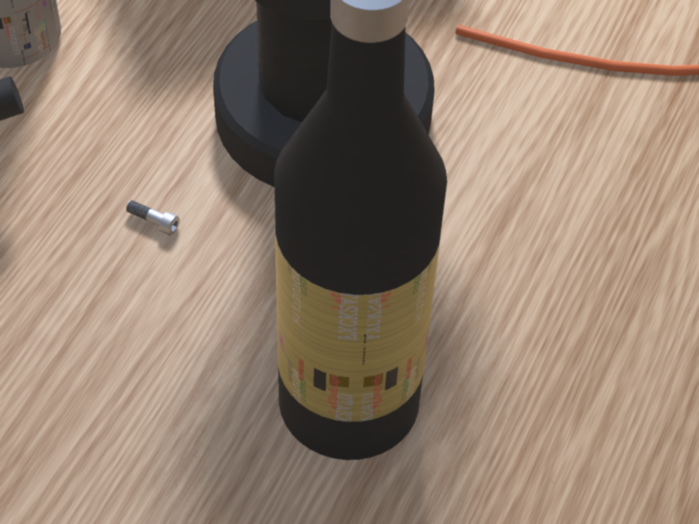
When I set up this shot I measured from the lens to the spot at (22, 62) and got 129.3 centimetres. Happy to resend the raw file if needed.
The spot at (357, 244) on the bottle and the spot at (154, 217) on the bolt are 35.7 centimetres apart.
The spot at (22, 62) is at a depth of 129.3 centimetres.
